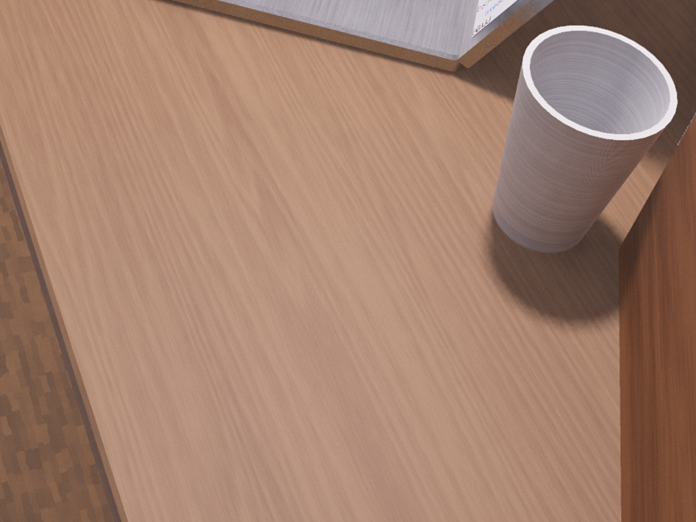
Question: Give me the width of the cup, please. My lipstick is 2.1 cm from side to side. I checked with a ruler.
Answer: 6 cm.

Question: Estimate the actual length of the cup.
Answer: 10.4 cm.

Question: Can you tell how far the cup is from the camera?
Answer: 44.1 cm.

